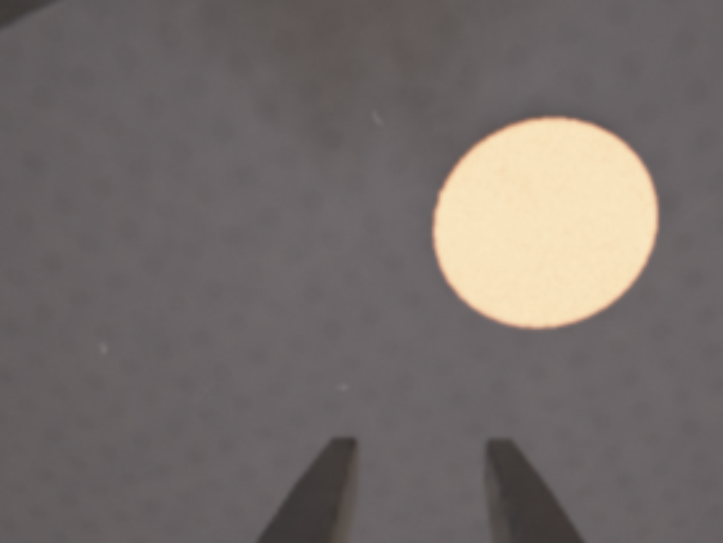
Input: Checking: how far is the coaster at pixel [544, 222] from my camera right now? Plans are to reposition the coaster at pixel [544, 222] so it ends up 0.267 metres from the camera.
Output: ~0.213 metres
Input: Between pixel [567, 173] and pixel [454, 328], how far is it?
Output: ~0.091 metres
